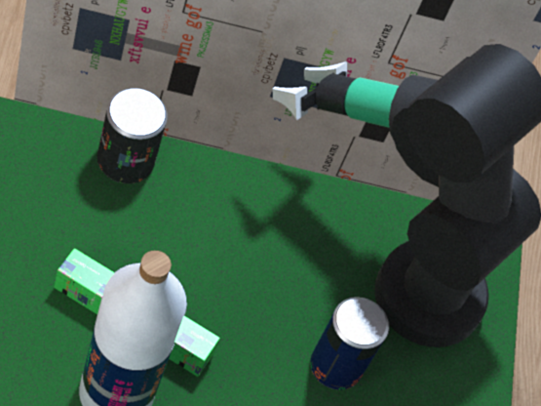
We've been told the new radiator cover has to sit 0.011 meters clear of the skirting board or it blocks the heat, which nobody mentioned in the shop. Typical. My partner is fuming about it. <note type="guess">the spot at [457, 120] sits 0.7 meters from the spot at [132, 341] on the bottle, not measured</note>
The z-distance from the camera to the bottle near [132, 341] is 1.63 meters.
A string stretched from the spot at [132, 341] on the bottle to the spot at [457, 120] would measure 0.41 meters.
